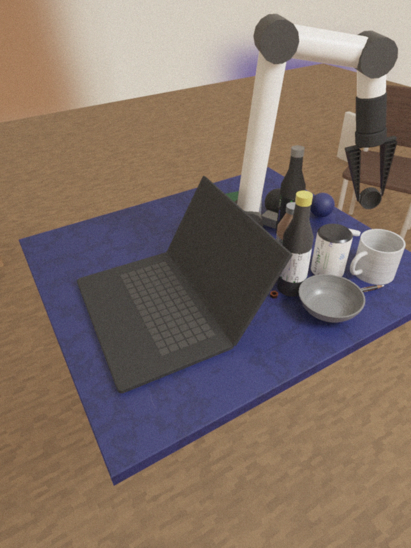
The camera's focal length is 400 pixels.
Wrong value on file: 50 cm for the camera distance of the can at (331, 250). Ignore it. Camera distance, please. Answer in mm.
858 mm

